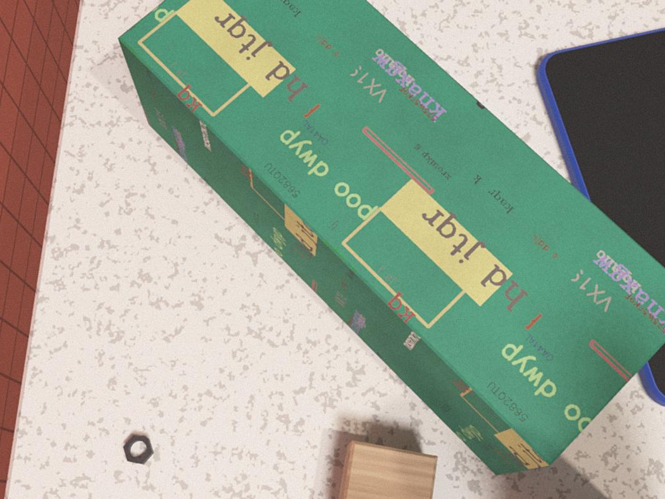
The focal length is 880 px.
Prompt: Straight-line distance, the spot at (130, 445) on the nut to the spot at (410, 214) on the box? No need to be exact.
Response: approximately 5 inches

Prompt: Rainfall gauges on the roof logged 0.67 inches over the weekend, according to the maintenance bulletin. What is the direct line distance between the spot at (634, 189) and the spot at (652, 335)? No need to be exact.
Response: approximately 4 inches

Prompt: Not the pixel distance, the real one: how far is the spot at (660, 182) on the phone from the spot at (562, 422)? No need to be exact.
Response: approximately 5 inches

